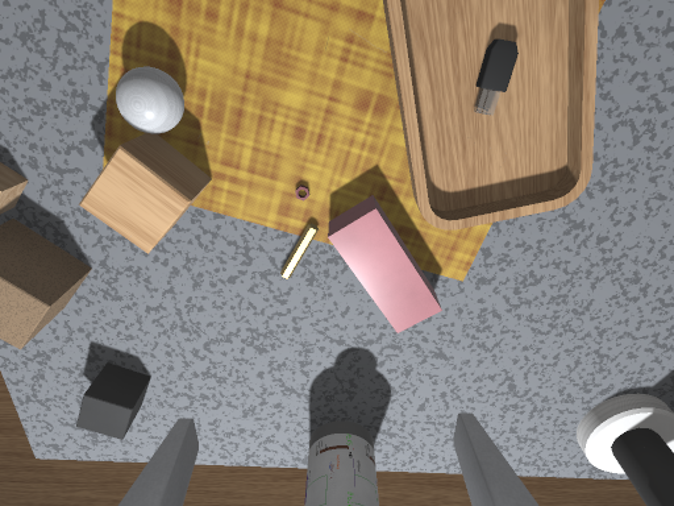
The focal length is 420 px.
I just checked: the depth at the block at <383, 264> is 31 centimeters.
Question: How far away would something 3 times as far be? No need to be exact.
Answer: 93 centimeters.

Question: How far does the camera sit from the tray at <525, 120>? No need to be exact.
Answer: About 29 centimeters.

